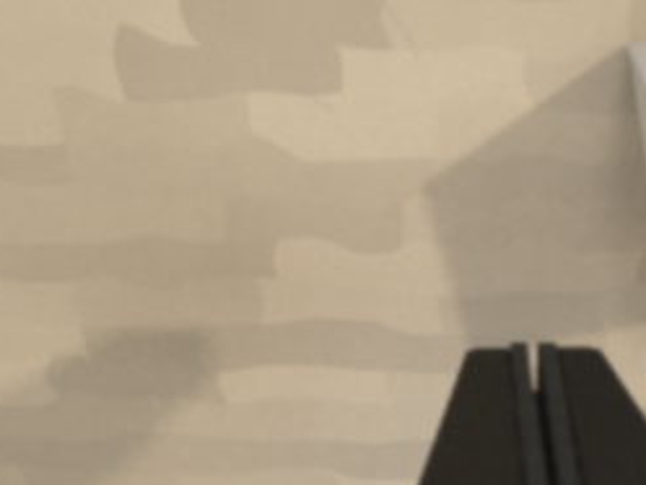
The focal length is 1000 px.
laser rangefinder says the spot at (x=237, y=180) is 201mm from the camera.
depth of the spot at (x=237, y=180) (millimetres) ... 201
